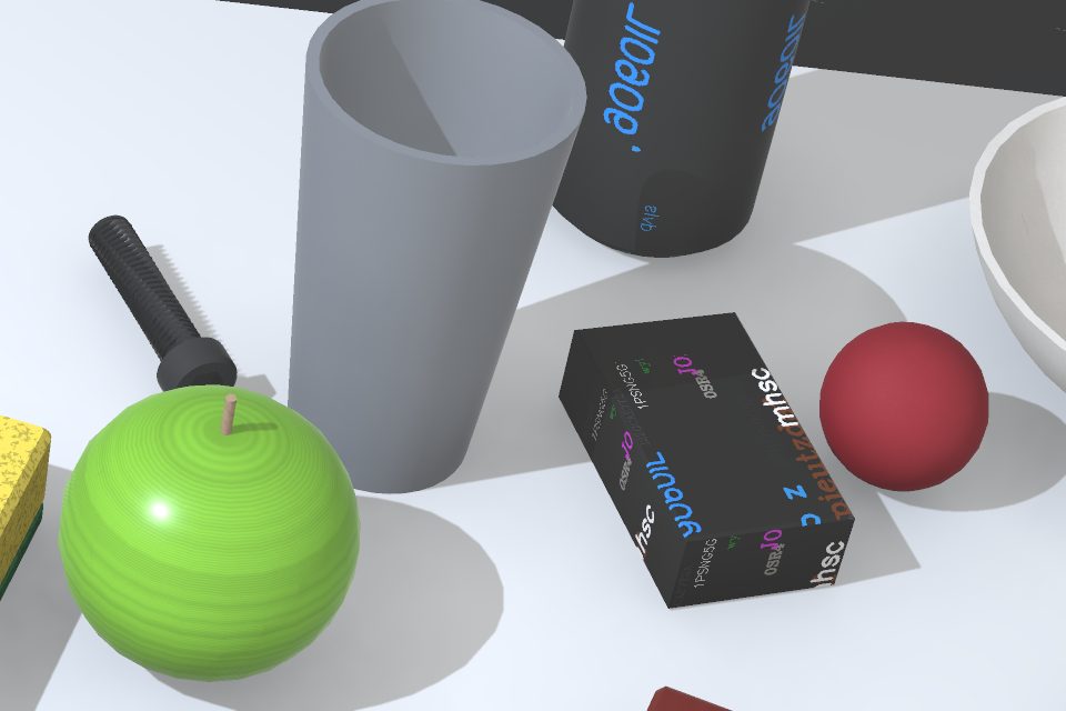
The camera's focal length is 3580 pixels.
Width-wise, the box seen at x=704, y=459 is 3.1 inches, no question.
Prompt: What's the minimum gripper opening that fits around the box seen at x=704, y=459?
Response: 3.1 inches

